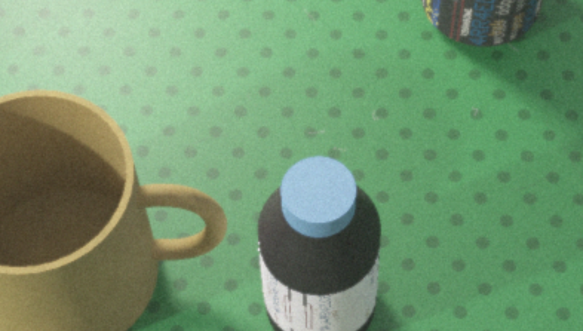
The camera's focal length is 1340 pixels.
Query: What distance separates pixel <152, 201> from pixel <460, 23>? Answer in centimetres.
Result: 20.3 centimetres
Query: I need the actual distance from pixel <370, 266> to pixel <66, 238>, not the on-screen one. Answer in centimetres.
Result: 16.7 centimetres
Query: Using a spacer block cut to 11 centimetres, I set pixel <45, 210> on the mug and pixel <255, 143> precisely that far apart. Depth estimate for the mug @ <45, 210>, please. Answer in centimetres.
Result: 65.9 centimetres
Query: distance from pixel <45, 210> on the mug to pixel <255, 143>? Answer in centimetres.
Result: 11 centimetres
